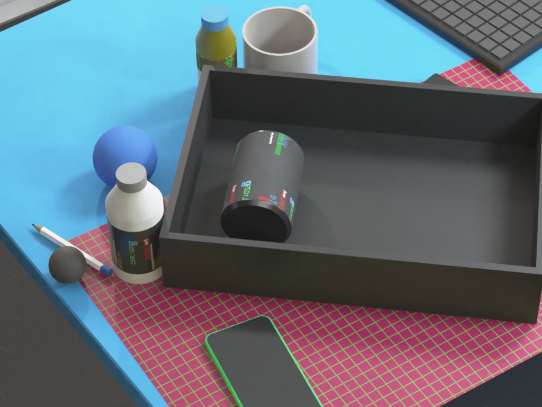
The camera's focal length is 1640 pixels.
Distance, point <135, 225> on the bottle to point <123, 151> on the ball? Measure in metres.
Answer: Approximately 0.13 m.
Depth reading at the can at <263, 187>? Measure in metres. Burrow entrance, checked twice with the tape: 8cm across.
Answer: Approximately 1.67 m.
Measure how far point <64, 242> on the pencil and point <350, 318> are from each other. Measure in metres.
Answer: Approximately 0.31 m.
